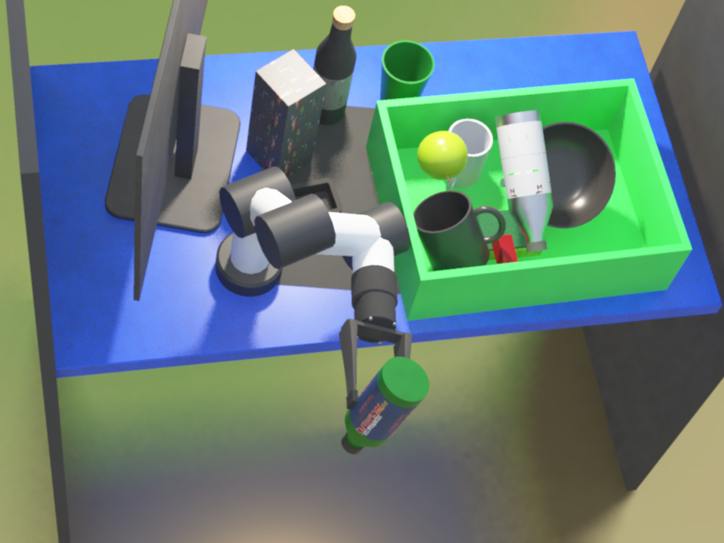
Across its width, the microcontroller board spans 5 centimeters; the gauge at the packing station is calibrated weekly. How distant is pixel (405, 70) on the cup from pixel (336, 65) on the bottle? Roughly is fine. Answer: 18 centimeters.
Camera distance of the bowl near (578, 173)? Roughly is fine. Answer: 232 centimeters.
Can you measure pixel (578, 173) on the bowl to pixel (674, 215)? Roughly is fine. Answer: 17 centimeters.
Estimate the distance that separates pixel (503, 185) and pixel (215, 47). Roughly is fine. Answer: 124 centimeters.
